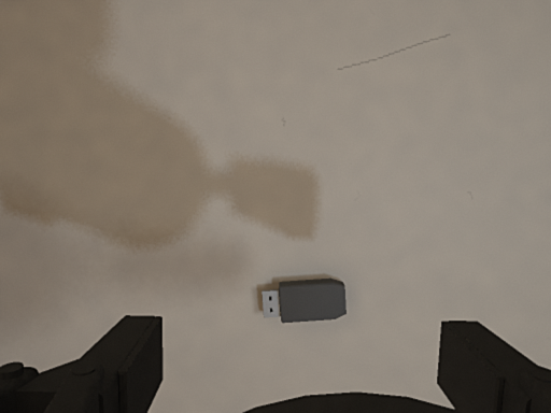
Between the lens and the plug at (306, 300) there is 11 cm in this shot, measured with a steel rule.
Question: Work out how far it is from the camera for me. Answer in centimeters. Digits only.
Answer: 11

